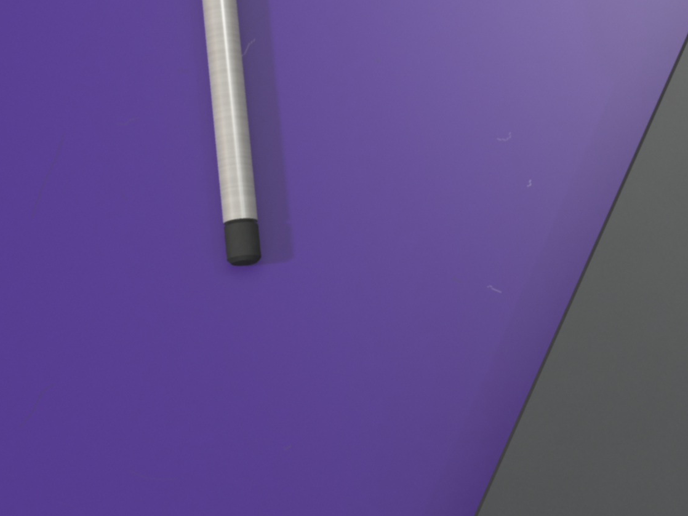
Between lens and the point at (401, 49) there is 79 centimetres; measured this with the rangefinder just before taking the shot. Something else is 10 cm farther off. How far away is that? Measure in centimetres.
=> 89
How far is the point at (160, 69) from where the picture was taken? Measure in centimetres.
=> 78.9
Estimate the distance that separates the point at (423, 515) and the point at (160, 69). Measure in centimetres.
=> 12.7
